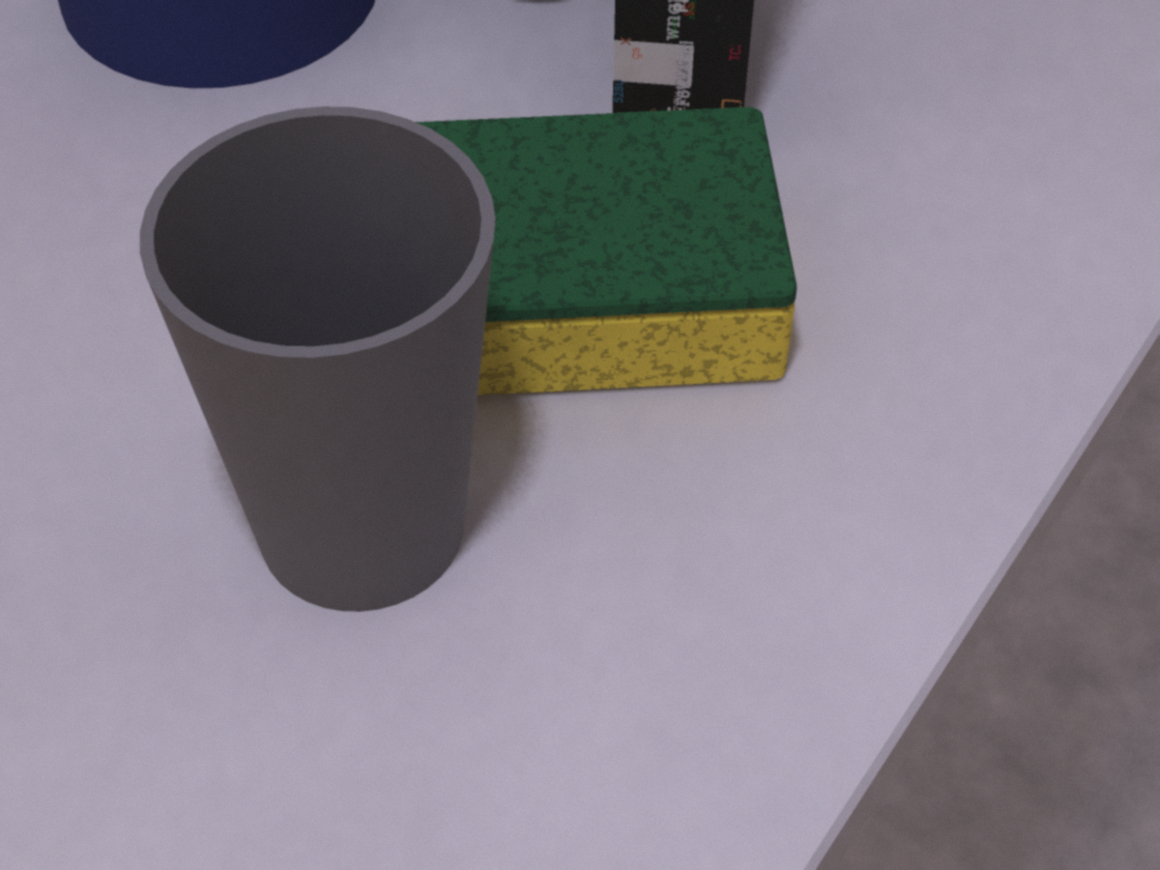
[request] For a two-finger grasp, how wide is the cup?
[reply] Close to 7cm.
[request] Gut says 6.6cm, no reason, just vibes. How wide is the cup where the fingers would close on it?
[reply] Around 7cm, I'd say.
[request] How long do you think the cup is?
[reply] close to 12.2cm
